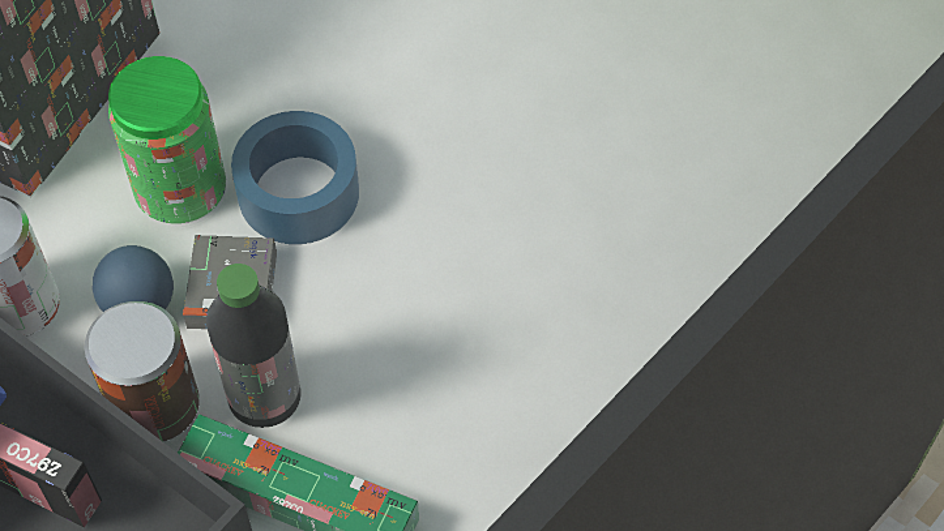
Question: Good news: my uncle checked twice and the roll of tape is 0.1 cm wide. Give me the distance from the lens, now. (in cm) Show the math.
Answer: 0.1 cm can't be right, so I'll go by the picture.
Actual size ~ 10.3 cm
Edges: (235, 187), (355, 167)
Size in pixels = sqrt((355 - 235)**2 + (187 - 167)**2) = 122 px
Focal length ~ 1710 px
Depth = focal length * actual size / size in pixels = 1710 * 10.3 / 122 = 144.4 cm
